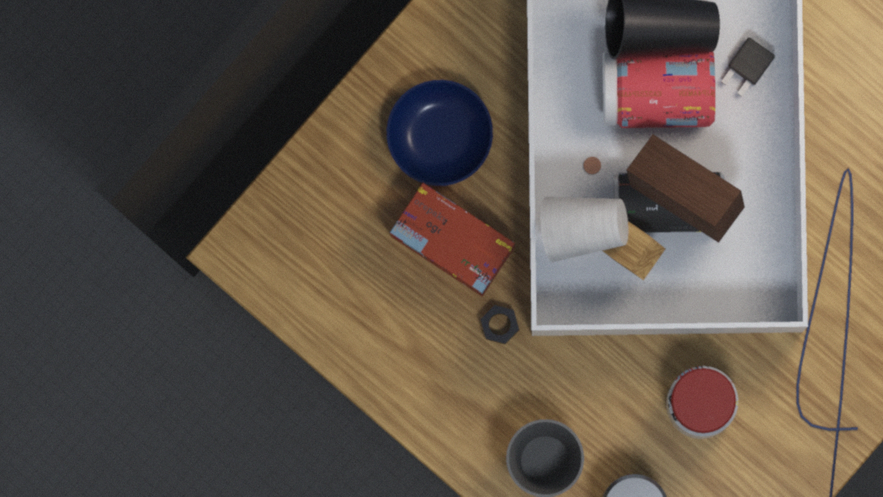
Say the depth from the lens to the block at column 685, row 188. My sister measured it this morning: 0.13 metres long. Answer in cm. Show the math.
Physical size = 13.0 cm (your figure)
Opposite edges: (636, 156), (735, 220)
Size in the image = sqrt((735 - 636)^2 + (220 - 156)^2) = 118 px
Focal length: about 5030 px
Depth = focal length * physical size / size in the image = 5030 * 13.0 / 118 = 554.2 cm
